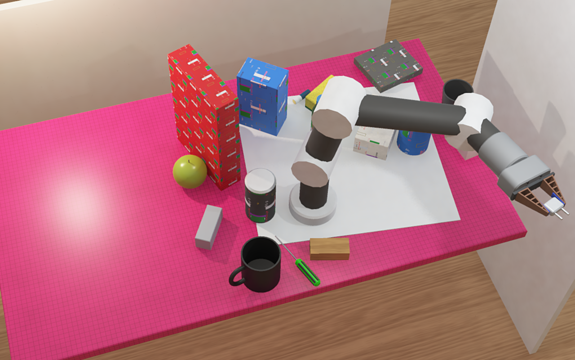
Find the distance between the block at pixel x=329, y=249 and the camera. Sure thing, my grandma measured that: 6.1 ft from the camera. 6.1 ft.
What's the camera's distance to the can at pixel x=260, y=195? Approx. 6 ft.
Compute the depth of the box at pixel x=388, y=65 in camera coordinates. Approx. 7.1 ft.
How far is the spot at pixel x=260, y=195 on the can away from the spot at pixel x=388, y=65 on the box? Approx. 1.8 ft.
